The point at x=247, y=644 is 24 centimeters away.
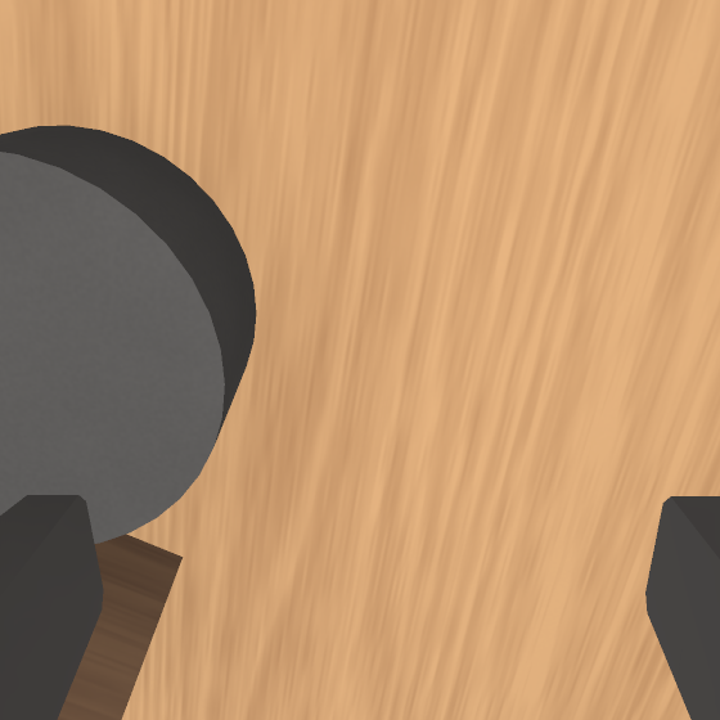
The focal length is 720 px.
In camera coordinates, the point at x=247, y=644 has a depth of 24 centimeters.
